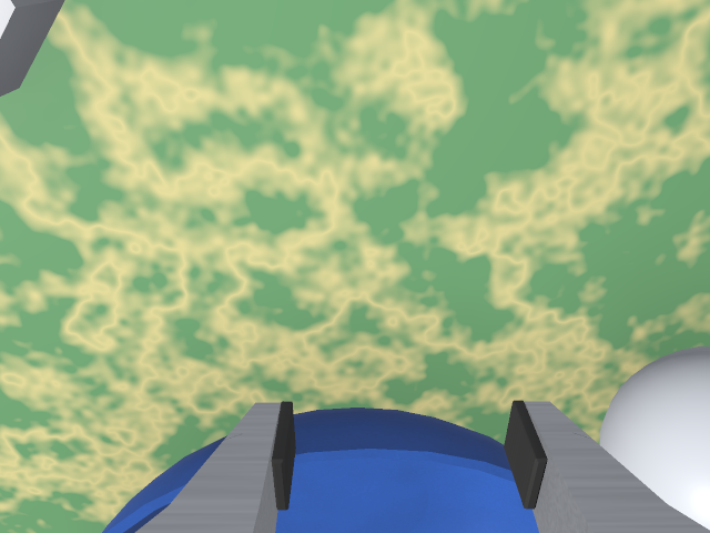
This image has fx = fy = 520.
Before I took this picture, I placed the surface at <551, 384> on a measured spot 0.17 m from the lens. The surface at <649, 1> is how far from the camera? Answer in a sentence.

The depth is 0.11 m.

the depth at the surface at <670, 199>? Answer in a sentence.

That's 0.14 m.

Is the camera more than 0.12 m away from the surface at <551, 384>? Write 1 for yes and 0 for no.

1

